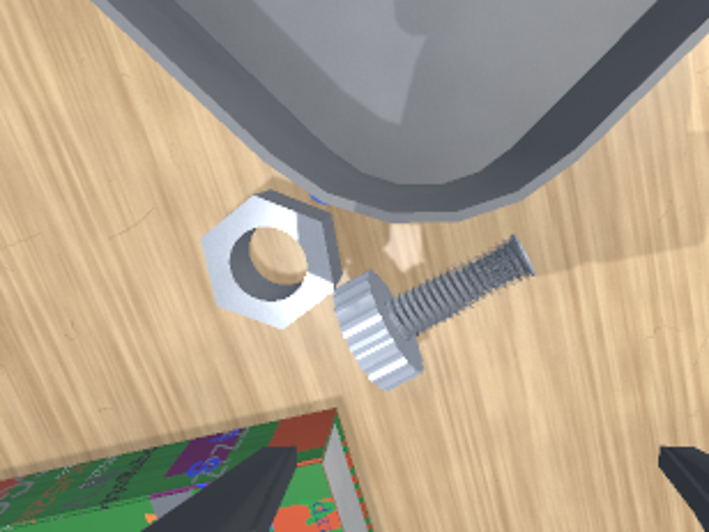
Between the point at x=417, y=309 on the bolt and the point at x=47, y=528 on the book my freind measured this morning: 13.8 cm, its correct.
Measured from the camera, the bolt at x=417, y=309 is 16.1 cm away.
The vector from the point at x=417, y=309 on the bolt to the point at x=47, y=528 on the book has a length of 13.8 cm.
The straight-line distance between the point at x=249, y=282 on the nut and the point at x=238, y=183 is 3.4 cm.
